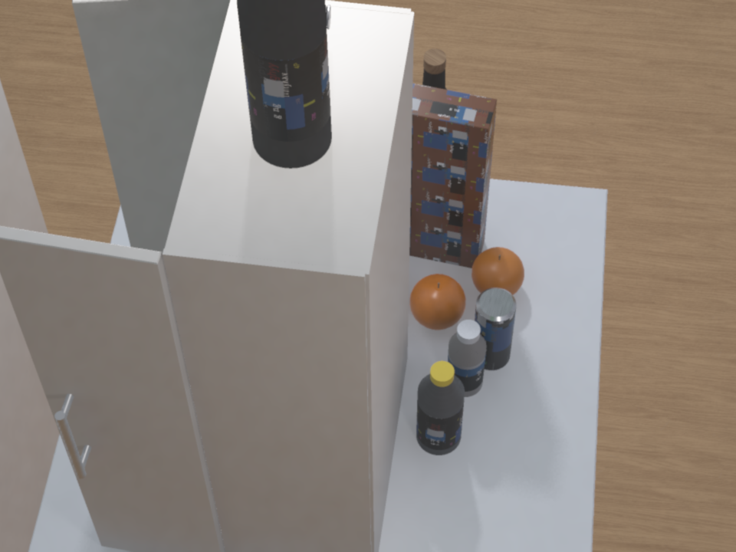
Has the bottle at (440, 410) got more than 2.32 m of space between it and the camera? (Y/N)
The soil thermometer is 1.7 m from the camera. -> N
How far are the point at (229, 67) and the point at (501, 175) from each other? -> approximately 1.67 m
